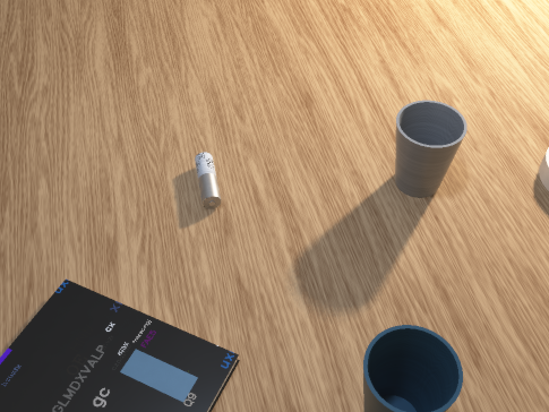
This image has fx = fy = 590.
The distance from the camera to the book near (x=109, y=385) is 513 mm.
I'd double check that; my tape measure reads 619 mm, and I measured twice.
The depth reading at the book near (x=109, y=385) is 619 mm.
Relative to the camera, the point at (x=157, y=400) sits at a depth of 607 mm.
